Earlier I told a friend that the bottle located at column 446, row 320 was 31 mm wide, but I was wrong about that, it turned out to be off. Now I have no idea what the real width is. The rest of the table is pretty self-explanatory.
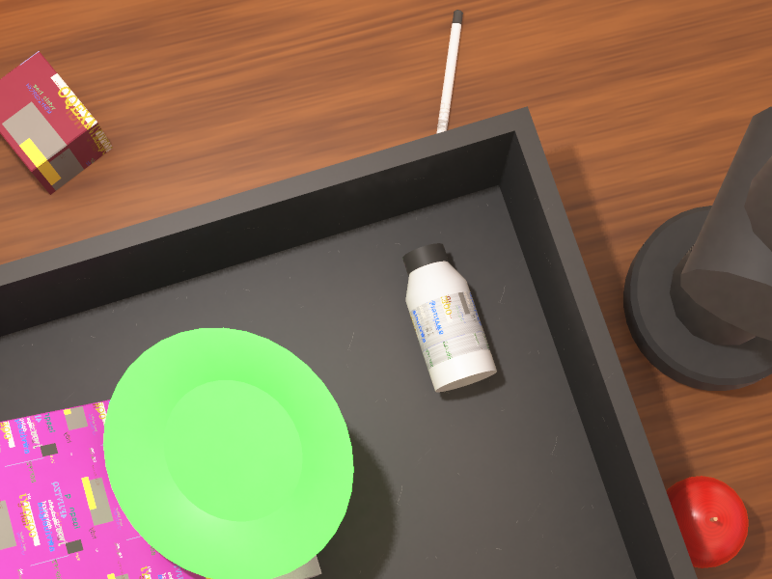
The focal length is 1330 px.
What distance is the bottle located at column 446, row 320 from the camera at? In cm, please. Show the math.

Actual size ≈ 4.3 cm
Endpoints: (414, 325), (474, 306)
Apparent size = √((474 − 414)² + (325 − 306)²) = 63 px
Depth = focal length × actual size ÷ apparent size = 1330 × 4.3 ÷ 63 = 90.8 cm
